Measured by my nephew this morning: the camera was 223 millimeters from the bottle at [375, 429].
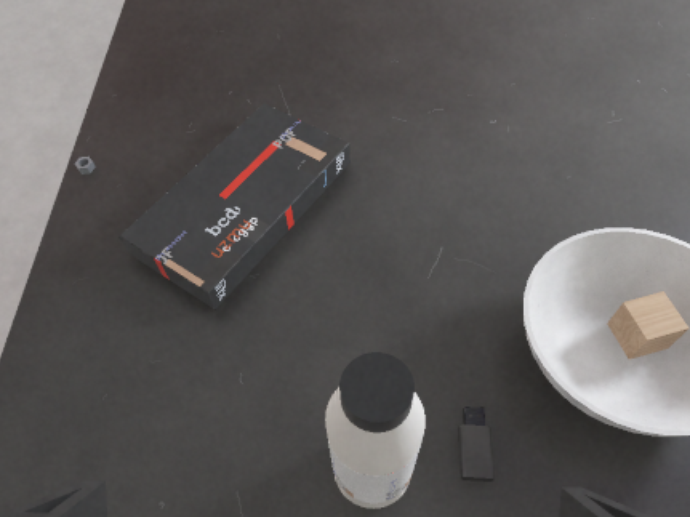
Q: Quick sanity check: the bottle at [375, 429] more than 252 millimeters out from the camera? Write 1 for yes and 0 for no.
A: 0
